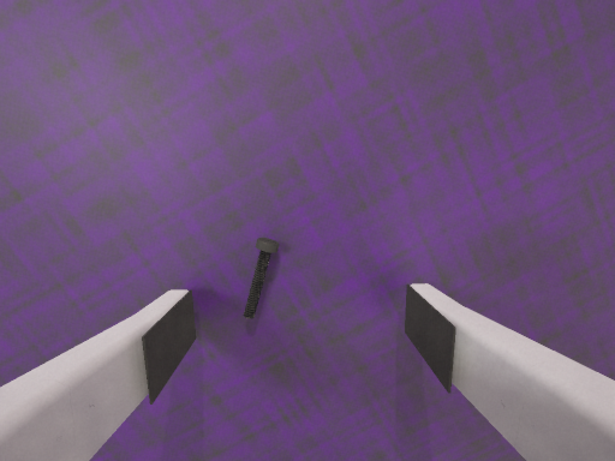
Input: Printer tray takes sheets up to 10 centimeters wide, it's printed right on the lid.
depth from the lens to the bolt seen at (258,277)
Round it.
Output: 11 centimeters
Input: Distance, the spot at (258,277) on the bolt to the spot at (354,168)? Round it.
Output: 6 centimeters
